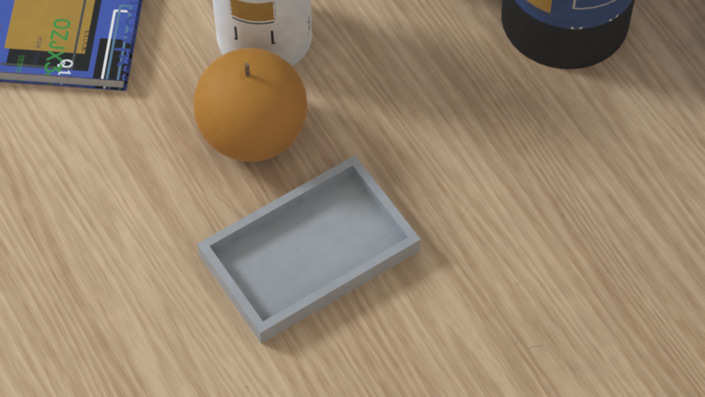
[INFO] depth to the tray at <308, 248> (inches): 40.5
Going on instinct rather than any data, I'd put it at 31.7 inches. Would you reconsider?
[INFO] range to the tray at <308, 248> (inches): 40.5
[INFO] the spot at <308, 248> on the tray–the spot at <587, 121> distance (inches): 7.1
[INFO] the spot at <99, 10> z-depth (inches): 43.3
